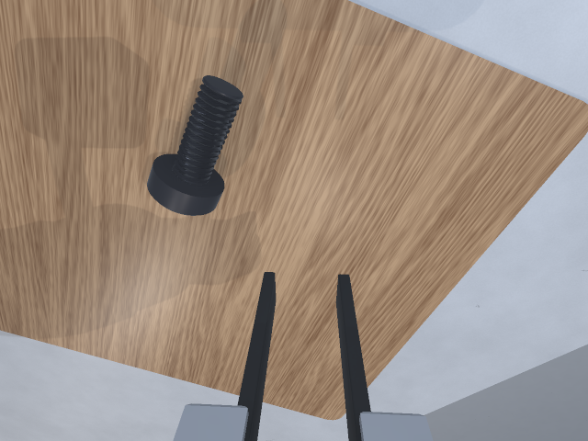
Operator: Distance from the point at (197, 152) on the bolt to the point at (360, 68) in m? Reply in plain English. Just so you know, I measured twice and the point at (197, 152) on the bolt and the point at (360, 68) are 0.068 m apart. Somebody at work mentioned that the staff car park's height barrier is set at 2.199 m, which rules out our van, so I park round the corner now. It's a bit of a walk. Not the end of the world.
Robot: Straight-line distance, the point at (197, 152) on the bolt to the point at (360, 68): 0.068 m.
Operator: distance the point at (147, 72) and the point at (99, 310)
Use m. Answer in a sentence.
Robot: The segment joining the point at (147, 72) and the point at (99, 310) has a length of 0.153 m.
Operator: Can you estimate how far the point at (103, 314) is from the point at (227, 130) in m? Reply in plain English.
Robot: Straight-line distance, the point at (227, 130) to the point at (103, 314): 0.159 m.
